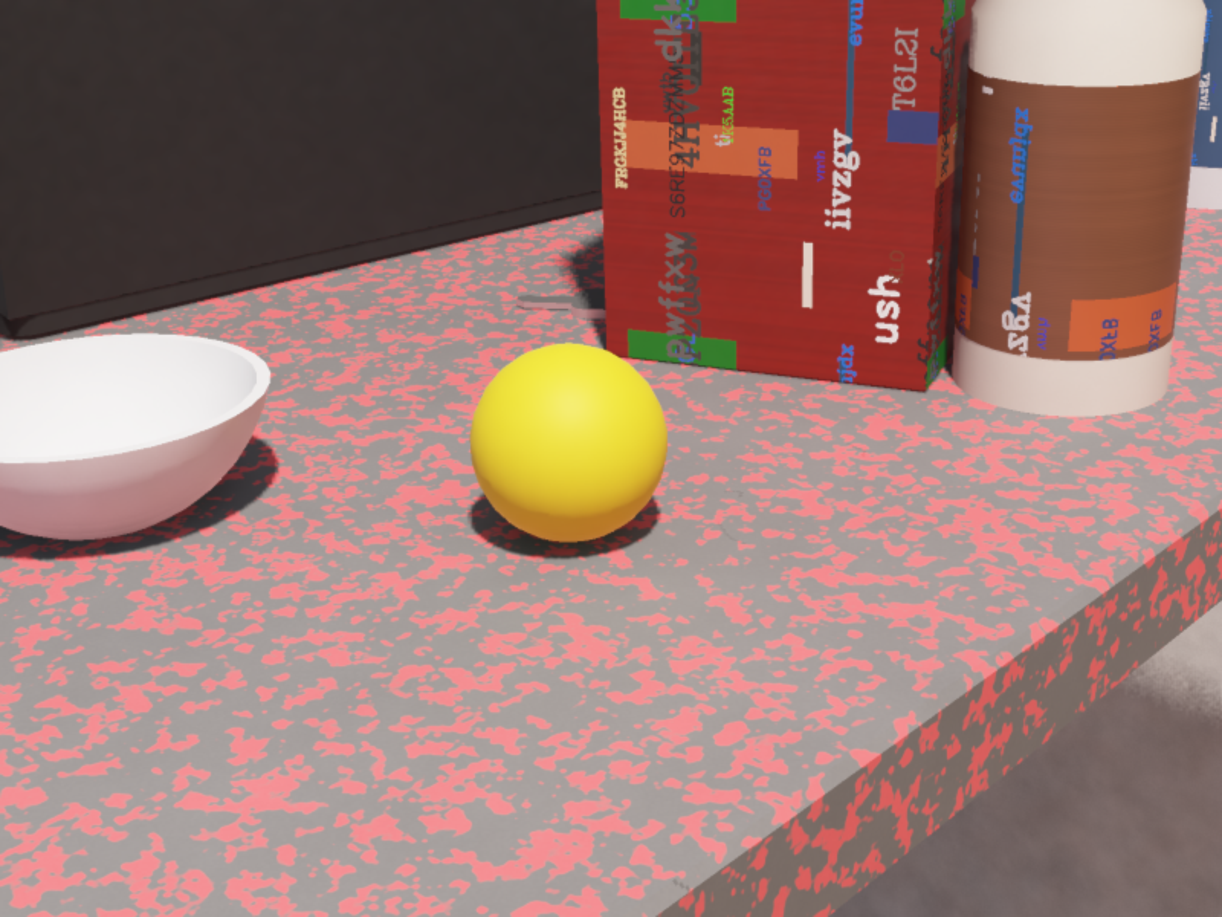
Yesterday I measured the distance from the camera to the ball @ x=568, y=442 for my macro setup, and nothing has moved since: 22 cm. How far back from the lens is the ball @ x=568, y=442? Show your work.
Depth ≈ 22.0 cm (as stated)
Answer: 22.0 cm
